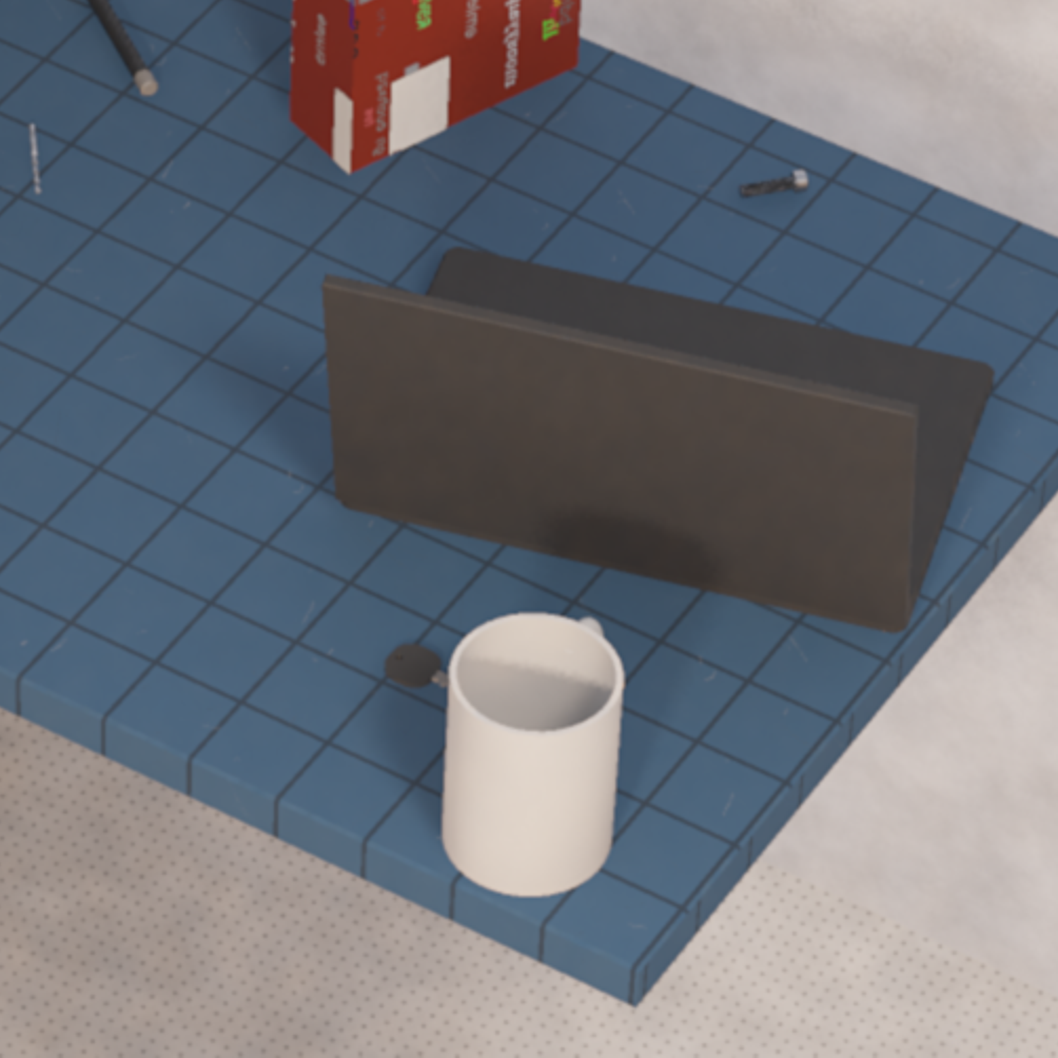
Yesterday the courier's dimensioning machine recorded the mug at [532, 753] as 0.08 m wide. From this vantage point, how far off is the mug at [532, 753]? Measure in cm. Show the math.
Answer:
Real size = 8.0 cm (your figure)
Opposite edges: (448, 750), (616, 758)
Apparent size = sqrt((616 - 448)^2 + (758 - 750)^2) = 168 px
Focal length ≈ 7400 px
Depth = focal length * real size / apparent size = 7400 * 8.0 / 168 = 352.4 cm
